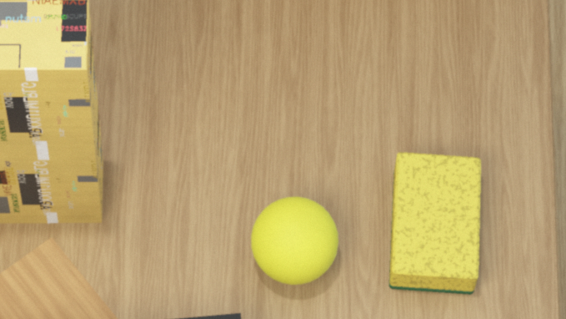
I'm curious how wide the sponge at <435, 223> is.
The sponge at <435, 223>: about 0.07 metres.

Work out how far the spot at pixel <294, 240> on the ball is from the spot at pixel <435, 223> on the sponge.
It's about 0.12 metres.

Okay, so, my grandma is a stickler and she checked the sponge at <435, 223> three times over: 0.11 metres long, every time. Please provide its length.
No need to estimate: it's 0.11 metres.

